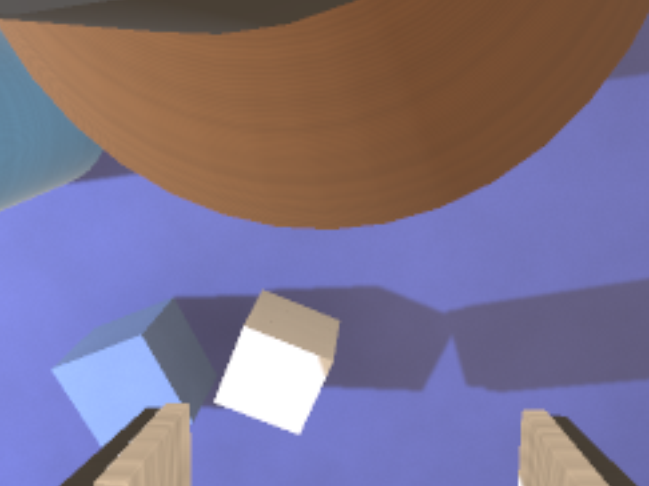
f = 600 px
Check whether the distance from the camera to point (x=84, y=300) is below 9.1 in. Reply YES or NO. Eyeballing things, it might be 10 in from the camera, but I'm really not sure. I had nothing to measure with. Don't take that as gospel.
YES
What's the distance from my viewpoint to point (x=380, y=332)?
7.5 in
